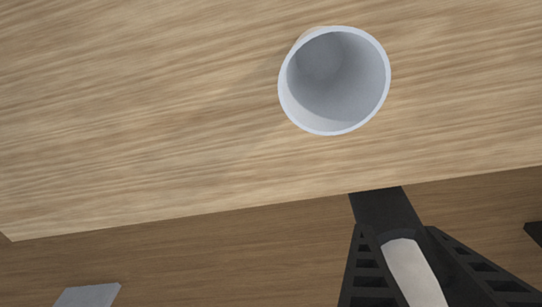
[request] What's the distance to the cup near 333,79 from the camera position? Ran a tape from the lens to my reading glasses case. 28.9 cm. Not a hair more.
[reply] 25.3 cm
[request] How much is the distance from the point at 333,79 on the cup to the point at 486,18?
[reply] 13.9 cm
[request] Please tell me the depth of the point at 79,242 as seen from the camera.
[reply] 141.8 cm
